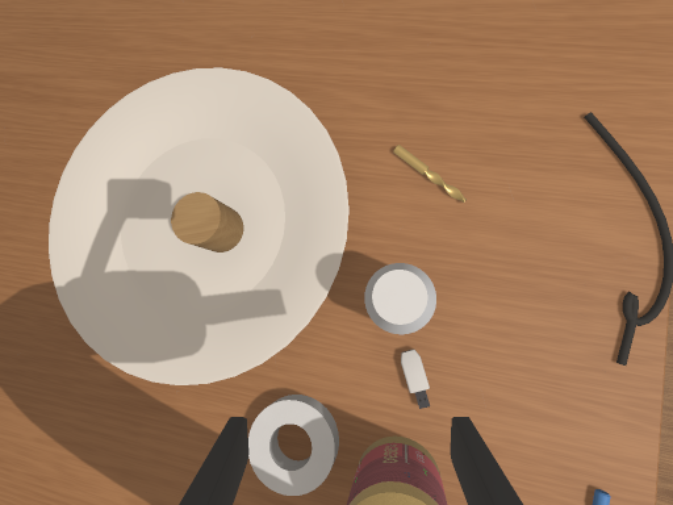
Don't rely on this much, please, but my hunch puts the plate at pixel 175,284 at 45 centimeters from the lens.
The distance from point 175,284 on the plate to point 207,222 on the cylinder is 8 centimeters.
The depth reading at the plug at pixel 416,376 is 28 centimeters.
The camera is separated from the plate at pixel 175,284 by 33 centimeters.
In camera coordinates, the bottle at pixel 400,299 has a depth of 21 centimeters.
